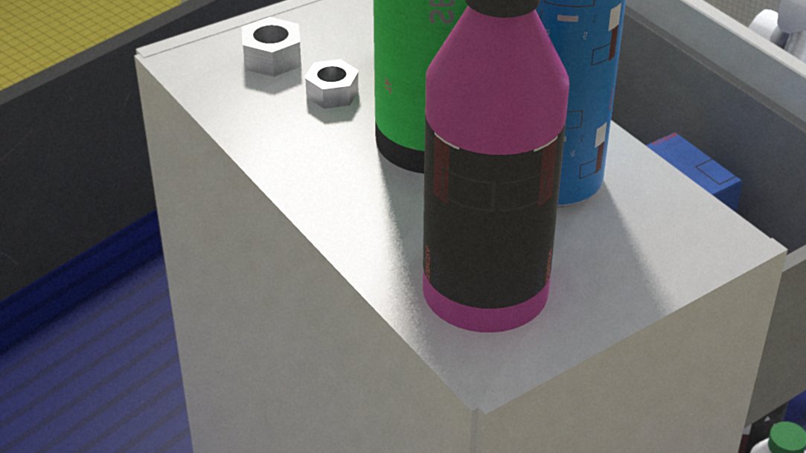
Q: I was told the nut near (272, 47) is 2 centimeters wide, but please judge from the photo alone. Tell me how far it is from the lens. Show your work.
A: Actual size ~ 3.1 cm
Opposite edges: (243, 49), (299, 44)
Size in pixels = sqrt((299 - 243)**2 + (49 - 44)**2) = 56 px
Focal length ~ 1310 px
Distance from the camera = focal length * actual size / size in pixels = 1310 * 3.1 / 56 = 72.5 cm
